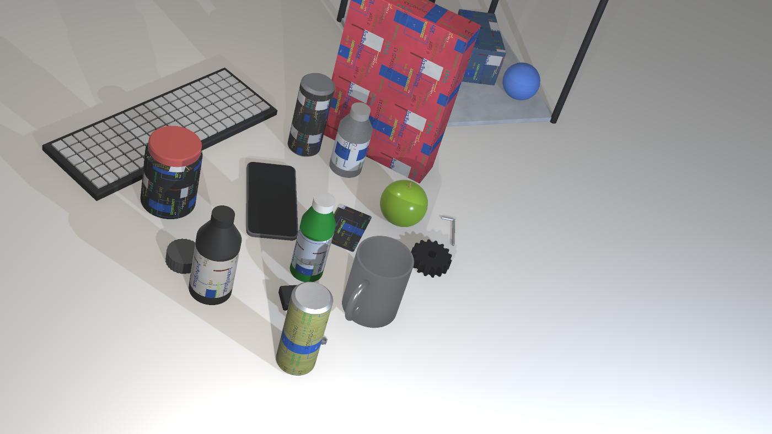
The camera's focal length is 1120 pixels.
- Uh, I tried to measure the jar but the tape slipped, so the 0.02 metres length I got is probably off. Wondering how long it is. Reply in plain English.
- That's around 0.13 metres.
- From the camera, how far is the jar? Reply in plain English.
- Close to 1.55 metres.
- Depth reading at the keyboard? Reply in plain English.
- It's 1.71 metres away.
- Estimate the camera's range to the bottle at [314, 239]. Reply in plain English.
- Its depth is about 1.54 metres.
